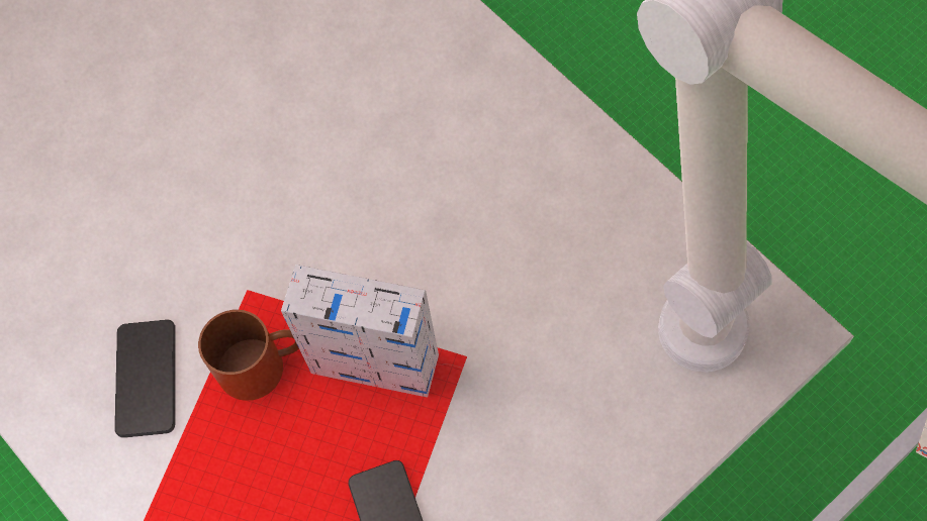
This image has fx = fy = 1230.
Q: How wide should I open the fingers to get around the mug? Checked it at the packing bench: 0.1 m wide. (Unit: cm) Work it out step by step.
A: Actual size = 10.0 cm (given)
There's nothing to calculate: the width is 10.0 cm.
